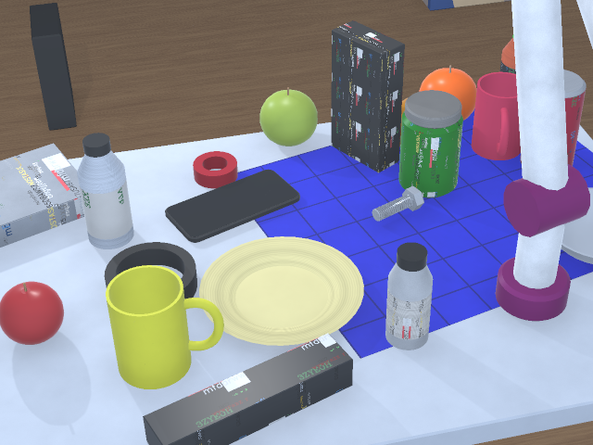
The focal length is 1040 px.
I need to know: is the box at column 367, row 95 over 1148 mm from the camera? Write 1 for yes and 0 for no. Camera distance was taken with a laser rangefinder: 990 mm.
0
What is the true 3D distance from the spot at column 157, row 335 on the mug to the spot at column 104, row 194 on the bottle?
183 mm.
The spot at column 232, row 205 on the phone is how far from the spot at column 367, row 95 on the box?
166 mm.
